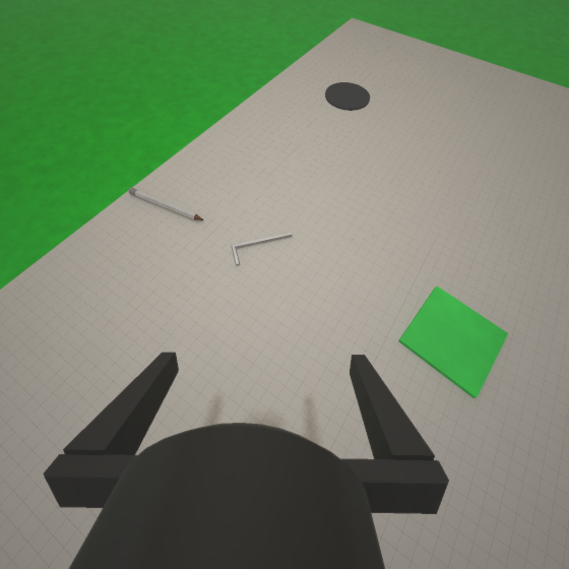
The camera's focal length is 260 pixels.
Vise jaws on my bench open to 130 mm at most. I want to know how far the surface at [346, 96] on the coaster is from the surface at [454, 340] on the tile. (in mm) 491
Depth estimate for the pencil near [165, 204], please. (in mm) 375
